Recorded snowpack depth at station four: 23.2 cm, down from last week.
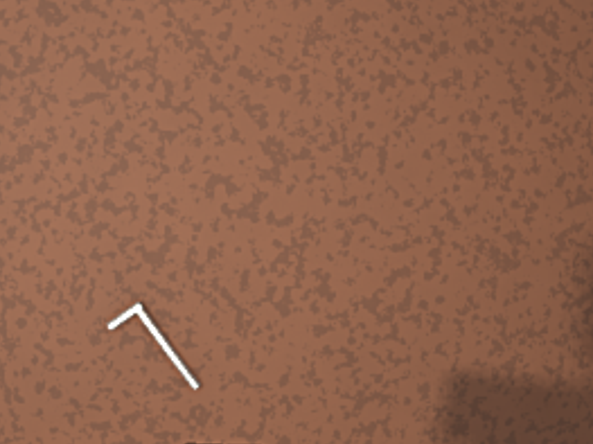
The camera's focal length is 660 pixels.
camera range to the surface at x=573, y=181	32.5 cm
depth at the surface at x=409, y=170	31.3 cm
